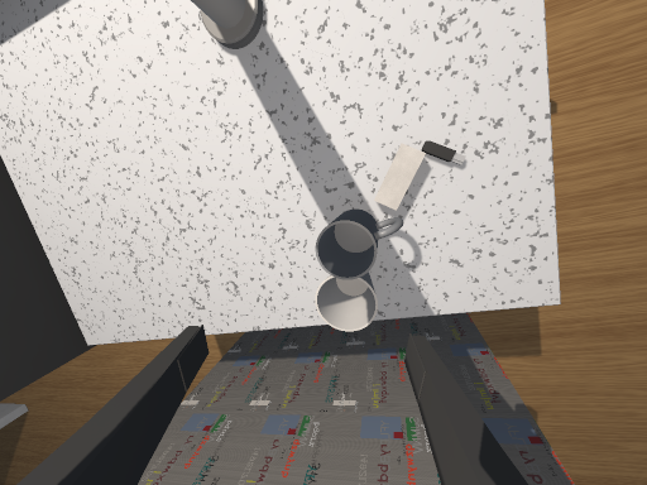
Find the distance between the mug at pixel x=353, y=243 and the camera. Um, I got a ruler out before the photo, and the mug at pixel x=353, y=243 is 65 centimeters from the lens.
It's 65 centimeters.
